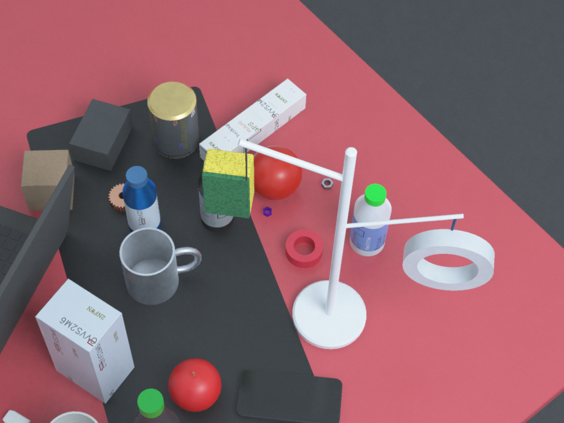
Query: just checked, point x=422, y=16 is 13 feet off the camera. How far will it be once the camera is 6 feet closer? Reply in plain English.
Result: That would be 7 feet.
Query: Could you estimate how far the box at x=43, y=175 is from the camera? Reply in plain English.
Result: It's 6.8 feet away.
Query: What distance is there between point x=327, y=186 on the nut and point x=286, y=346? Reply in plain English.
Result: 1.2 feet
